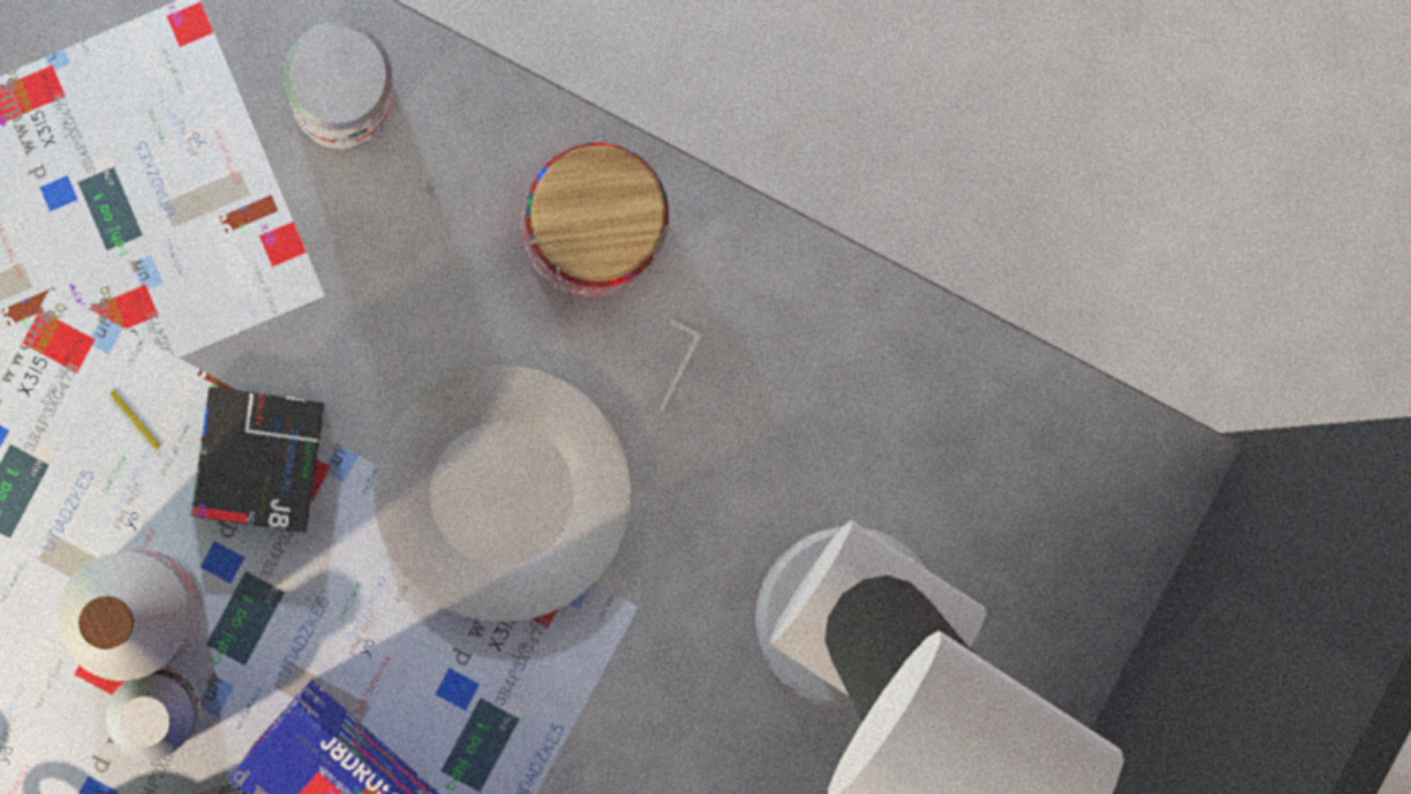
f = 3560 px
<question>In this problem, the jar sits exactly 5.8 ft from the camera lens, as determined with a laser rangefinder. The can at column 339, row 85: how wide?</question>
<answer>0.2 ft</answer>
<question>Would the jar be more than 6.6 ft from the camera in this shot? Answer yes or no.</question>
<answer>no</answer>
